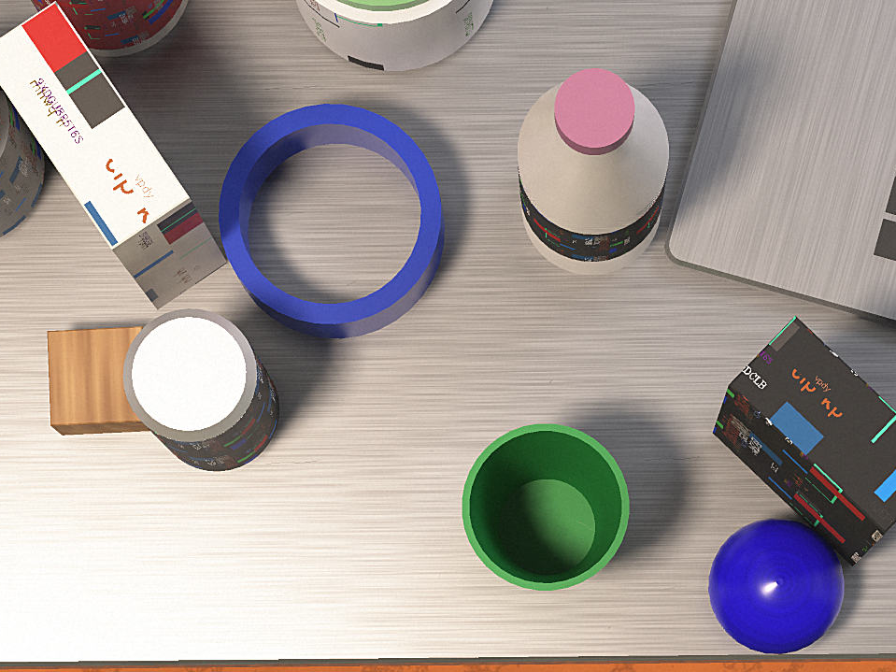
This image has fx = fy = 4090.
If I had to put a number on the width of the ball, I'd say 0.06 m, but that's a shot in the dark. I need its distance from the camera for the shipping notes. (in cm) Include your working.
Actual size: about 5.6 cm
Edges: (715, 556), (837, 616)
Size in pixels = sqrt((837 - 715)^2 + (616 - 556)^2) = 136 px
Depth = focal length * actual size / size in pixels = 4090 * 5.6 / 136 = 168.4 cm
